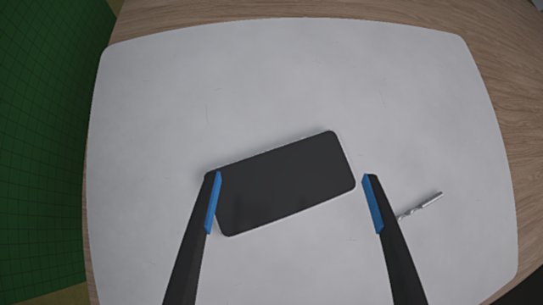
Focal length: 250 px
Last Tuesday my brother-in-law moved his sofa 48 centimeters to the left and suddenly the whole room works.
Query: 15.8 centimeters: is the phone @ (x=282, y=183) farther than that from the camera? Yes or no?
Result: yes
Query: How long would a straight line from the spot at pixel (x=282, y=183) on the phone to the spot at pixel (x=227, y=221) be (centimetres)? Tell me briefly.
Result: It comes to 6.1 centimeters.
